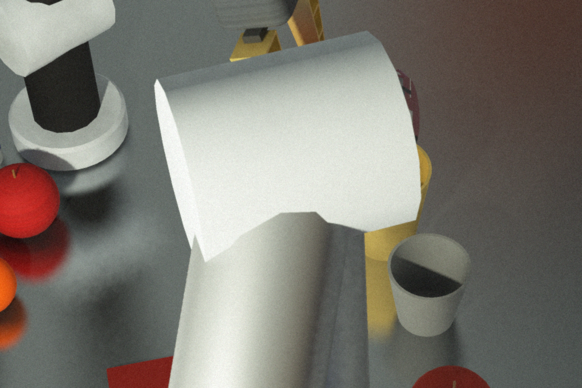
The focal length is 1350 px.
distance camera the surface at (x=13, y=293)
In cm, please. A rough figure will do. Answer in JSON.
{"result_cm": 132}
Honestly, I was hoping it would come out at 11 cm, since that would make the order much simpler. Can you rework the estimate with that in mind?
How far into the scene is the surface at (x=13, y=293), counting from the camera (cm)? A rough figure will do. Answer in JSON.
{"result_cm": 132}
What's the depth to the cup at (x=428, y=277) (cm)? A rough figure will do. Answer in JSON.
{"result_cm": 132}
